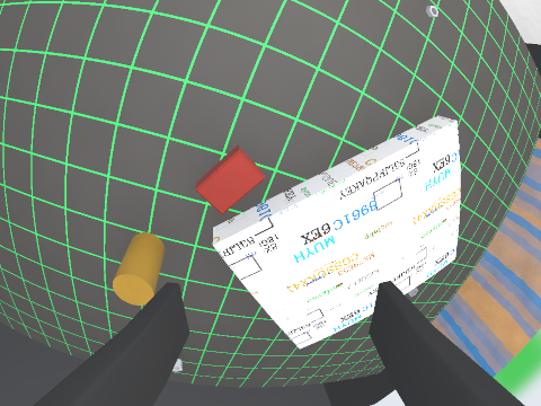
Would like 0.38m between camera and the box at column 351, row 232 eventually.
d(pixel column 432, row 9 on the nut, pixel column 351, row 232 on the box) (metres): 0.2
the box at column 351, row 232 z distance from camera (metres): 0.174
